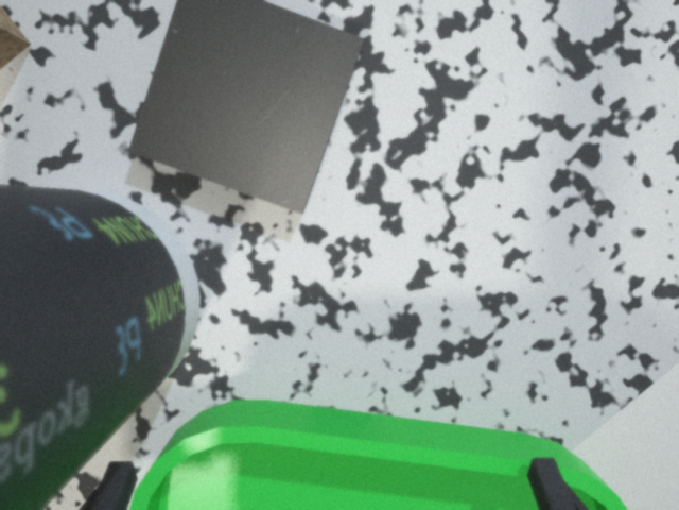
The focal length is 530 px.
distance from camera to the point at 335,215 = 14.4 cm
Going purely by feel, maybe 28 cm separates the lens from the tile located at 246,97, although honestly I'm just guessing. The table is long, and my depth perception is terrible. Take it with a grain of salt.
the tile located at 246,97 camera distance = 13.3 cm
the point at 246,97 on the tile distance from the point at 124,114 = 3.4 cm
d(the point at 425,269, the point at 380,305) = 1.6 cm
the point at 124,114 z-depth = 14 cm
